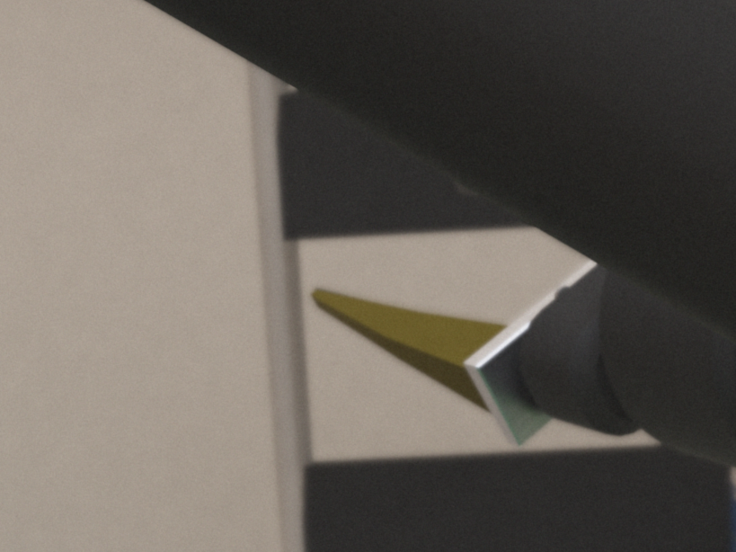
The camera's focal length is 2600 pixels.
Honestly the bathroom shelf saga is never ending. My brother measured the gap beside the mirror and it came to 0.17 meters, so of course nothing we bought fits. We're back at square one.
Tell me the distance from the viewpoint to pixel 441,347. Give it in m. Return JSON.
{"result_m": 0.62}
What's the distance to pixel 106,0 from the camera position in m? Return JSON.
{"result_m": 4.395}
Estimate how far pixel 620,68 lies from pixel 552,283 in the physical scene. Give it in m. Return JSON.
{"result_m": 2.757}
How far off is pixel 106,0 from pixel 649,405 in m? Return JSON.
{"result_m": 3.9}
